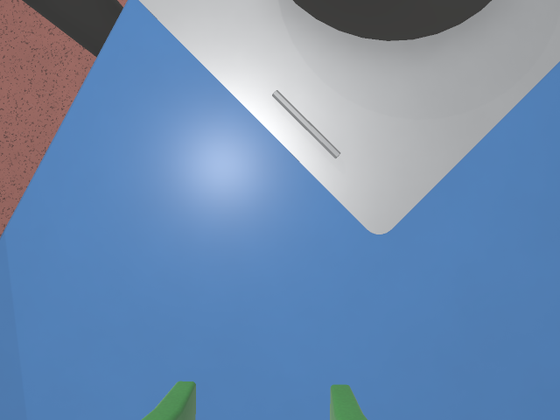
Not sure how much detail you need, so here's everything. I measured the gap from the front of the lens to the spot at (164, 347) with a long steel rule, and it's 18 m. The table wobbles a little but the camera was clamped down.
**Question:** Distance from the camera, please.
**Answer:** That 18 m doesn't fit this picture. I'd estimate 17.8 inches.

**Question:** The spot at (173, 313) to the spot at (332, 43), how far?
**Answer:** 10.3 inches

